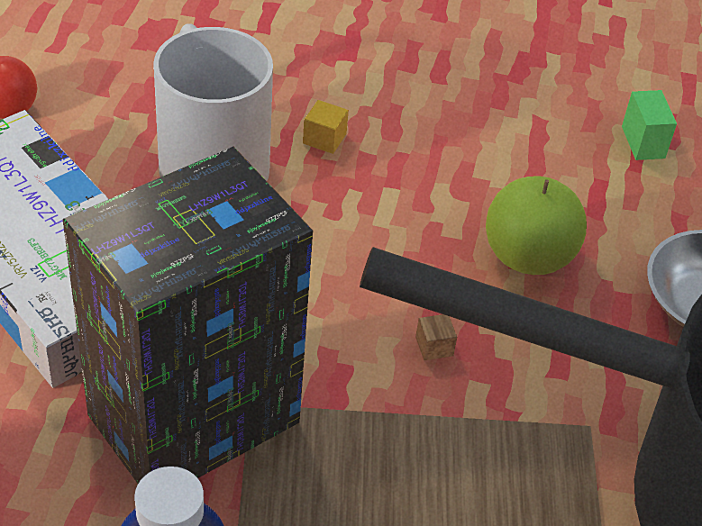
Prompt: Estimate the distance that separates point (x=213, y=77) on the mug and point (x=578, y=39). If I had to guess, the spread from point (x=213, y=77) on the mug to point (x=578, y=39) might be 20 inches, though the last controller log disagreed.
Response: approx. 12.1 inches

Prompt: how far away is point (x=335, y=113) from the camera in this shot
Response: approx. 36.8 inches

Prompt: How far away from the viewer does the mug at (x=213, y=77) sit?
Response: approx. 35.7 inches

